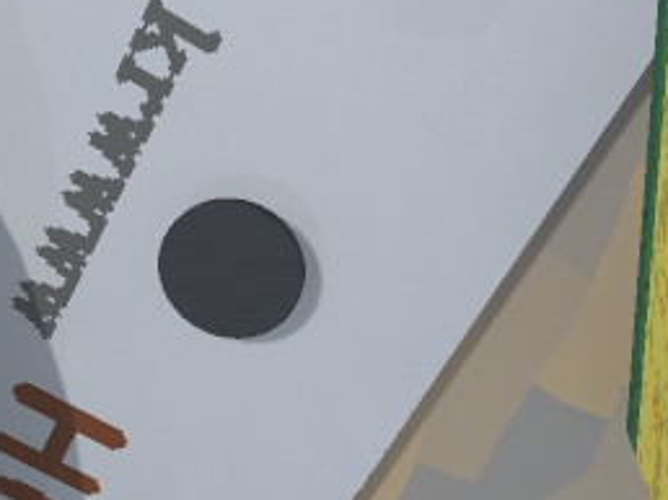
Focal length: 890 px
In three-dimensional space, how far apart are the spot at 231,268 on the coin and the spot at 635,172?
about 0.05 meters
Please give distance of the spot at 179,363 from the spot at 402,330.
about 0.03 meters
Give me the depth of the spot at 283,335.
about 0.12 meters
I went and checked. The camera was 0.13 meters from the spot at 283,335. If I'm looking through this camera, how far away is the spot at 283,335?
0.13 meters
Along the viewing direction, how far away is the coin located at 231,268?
about 0.13 meters
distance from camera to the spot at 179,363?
about 0.13 meters
